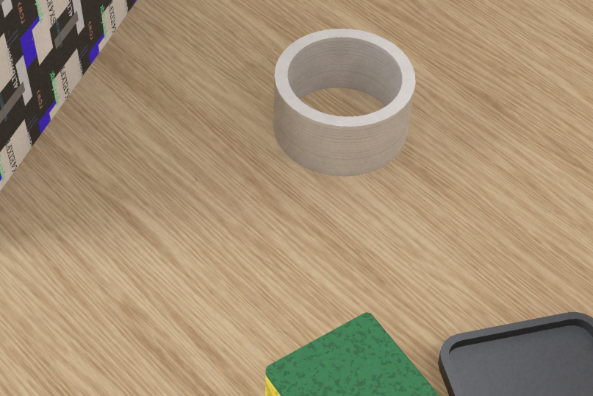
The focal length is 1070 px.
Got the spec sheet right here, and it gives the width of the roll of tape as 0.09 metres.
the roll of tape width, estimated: 0.09 metres.
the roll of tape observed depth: 0.76 metres.
